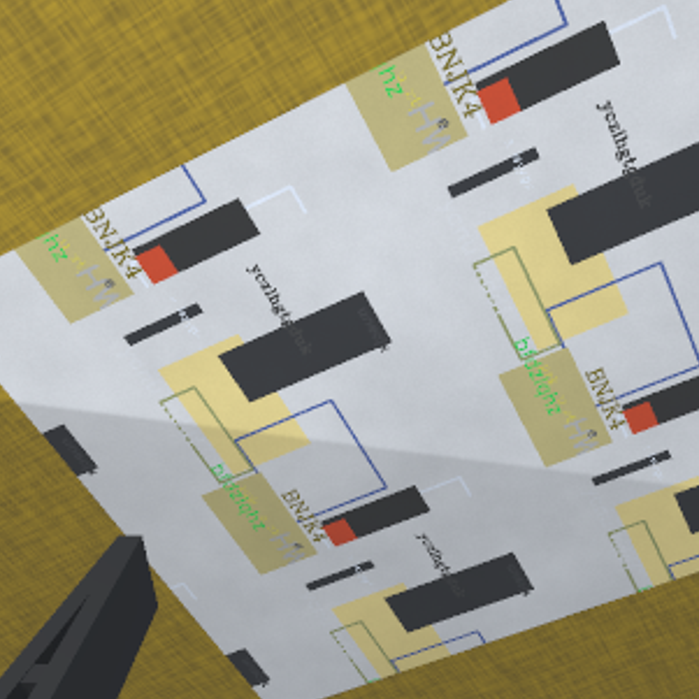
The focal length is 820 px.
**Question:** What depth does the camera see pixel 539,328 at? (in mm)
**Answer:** 252

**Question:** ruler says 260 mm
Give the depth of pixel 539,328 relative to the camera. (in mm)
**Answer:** 260

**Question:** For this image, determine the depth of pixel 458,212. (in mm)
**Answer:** 246

